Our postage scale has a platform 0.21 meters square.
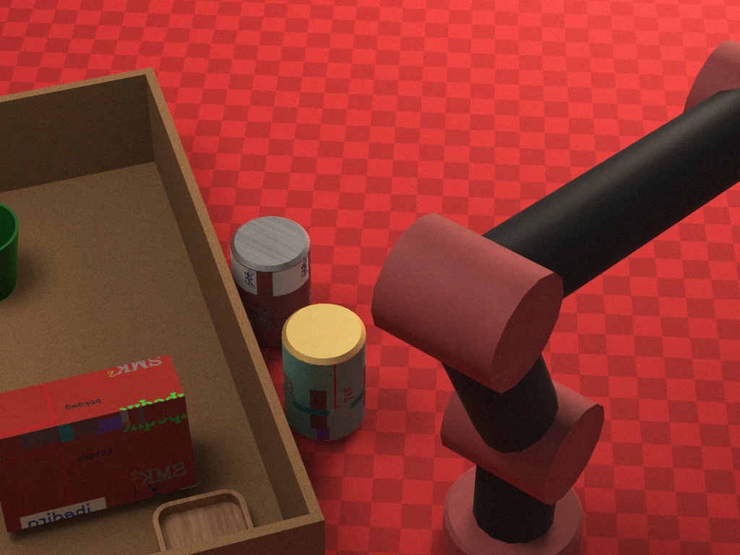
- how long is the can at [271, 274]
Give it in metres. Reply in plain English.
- Around 0.13 meters, longest side.
